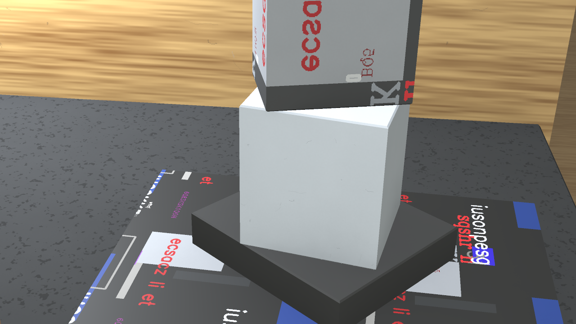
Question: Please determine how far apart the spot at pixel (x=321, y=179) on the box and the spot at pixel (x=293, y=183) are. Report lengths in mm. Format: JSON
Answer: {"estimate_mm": 14}

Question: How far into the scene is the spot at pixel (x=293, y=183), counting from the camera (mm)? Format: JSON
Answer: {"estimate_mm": 385}

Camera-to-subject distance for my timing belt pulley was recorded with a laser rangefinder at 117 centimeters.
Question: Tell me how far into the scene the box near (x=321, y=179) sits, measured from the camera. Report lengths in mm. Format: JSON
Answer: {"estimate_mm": 379}

